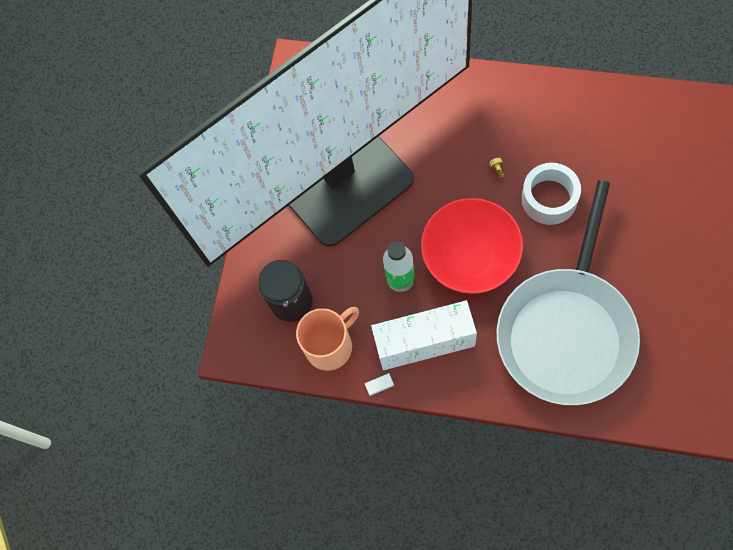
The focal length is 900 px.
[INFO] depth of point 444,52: 5ft
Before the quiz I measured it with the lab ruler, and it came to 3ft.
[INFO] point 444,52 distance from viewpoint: 3ft
